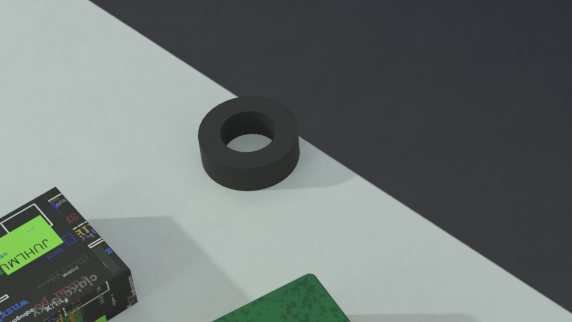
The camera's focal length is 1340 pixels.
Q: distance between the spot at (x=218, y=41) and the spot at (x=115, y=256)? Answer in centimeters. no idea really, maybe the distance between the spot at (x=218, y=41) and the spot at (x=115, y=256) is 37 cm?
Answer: 142.2 cm
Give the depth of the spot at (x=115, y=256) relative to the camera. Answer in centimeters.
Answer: 68.9 cm
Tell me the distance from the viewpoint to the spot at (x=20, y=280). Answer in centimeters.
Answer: 68.2 cm
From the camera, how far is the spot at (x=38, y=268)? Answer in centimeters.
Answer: 68.7 cm
